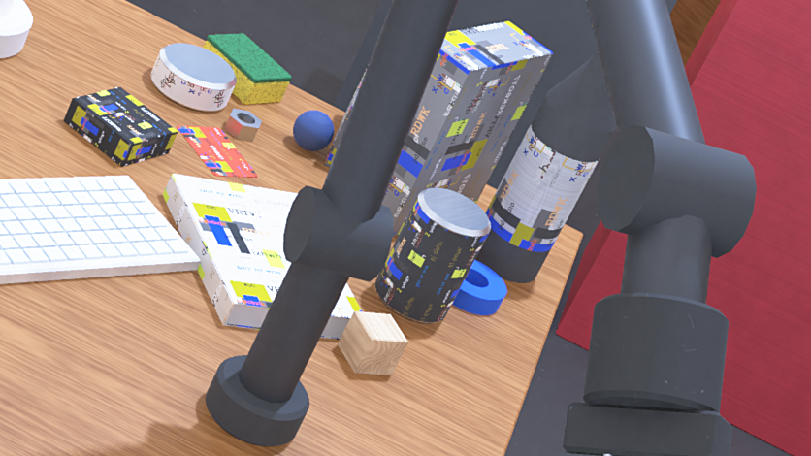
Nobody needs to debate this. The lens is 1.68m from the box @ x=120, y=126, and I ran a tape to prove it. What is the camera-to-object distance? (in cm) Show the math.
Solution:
Depth = 168.0 cm (as stated)
Answer: 168.0 cm
